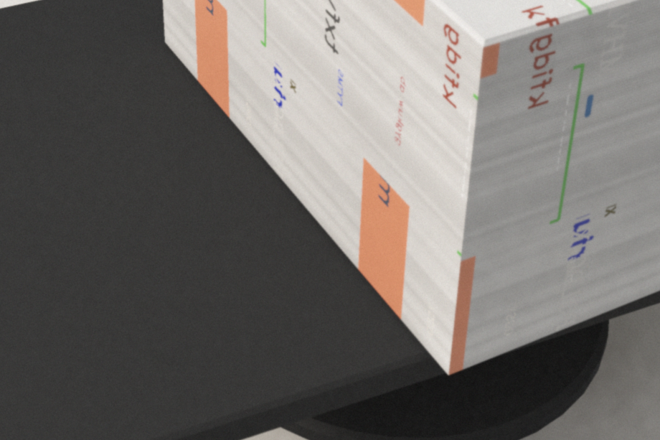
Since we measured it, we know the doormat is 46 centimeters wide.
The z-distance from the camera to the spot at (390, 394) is 38 centimeters.
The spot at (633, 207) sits 29.6 centimeters from the camera.
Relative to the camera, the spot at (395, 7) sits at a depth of 27.1 centimeters.
